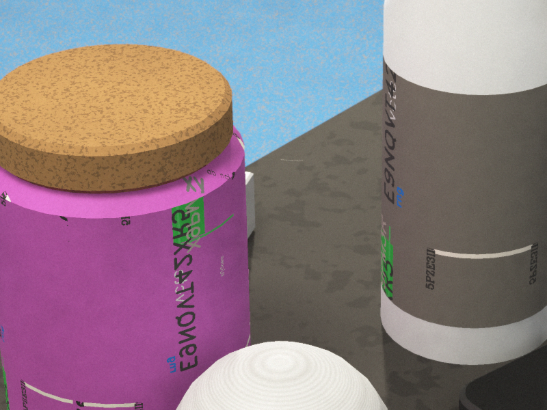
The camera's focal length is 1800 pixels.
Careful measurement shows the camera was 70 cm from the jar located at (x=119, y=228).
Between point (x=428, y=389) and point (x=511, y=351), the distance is 4.8 cm.
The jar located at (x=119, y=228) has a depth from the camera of 70 cm.
